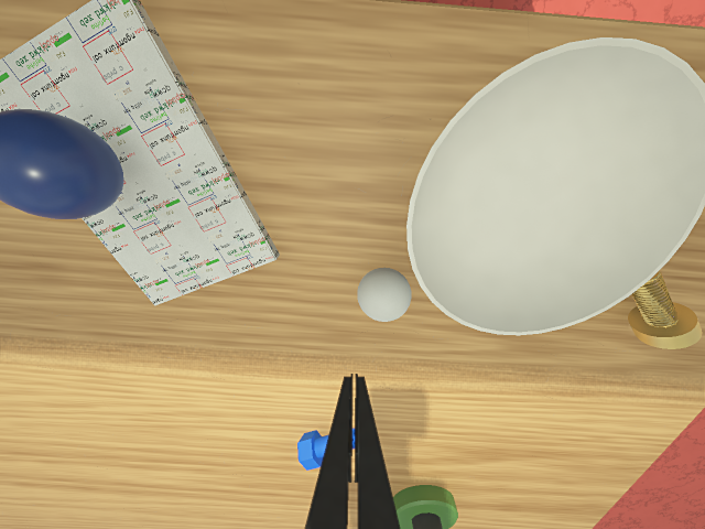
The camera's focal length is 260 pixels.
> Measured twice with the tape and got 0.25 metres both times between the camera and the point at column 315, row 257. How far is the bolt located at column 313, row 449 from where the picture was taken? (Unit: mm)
333 millimeters
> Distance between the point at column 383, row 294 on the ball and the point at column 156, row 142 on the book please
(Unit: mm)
212 millimeters
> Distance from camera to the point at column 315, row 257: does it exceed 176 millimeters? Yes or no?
yes
